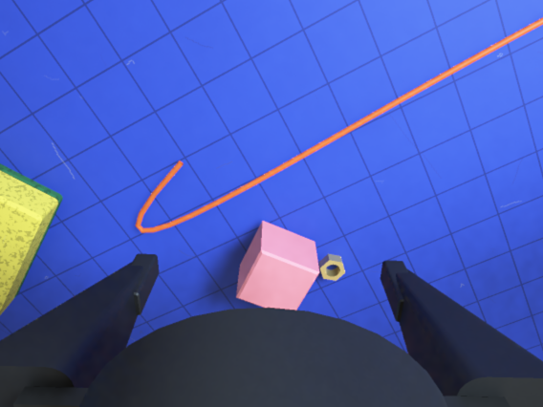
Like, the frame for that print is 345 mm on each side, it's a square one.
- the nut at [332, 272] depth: 317 mm
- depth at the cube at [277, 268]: 273 mm
